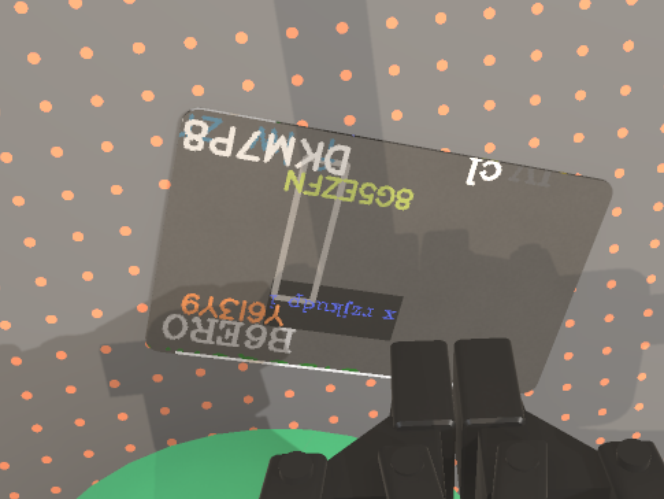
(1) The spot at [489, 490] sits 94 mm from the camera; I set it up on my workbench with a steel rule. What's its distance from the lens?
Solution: 94 mm.
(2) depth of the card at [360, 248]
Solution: ~139 mm.
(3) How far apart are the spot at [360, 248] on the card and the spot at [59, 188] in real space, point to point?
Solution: ~42 mm.
